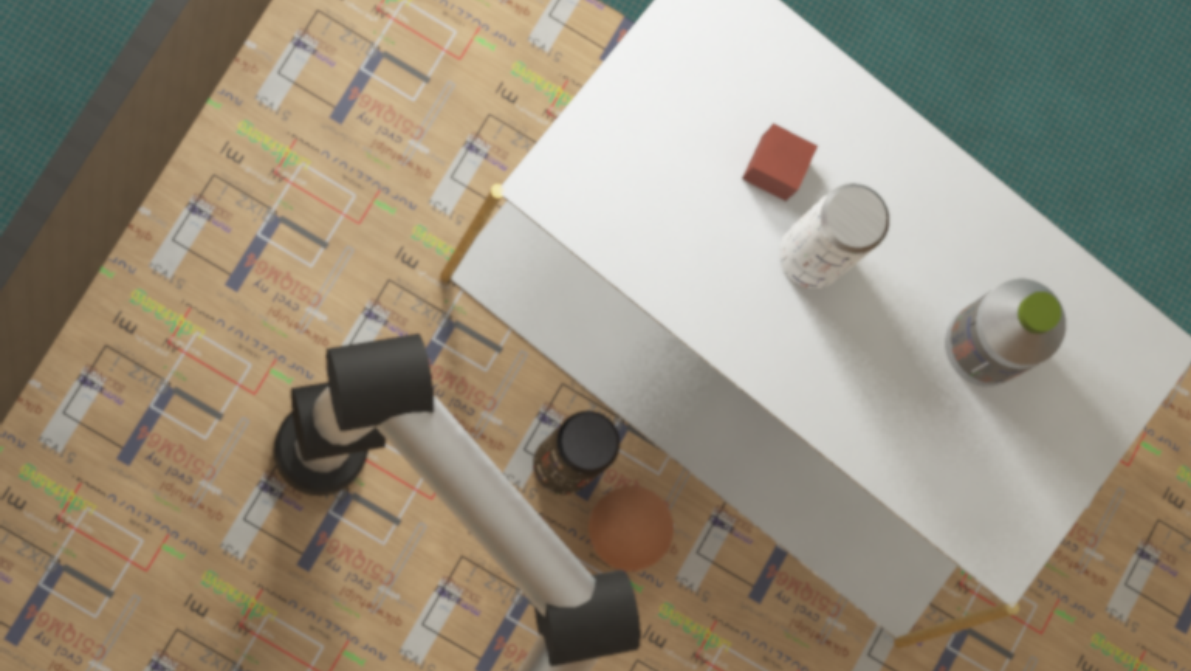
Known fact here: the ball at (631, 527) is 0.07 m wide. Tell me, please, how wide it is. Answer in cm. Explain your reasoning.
True span: about 7.0 cm (given)
No estimate is needed, so the answer is 7.0 cm.
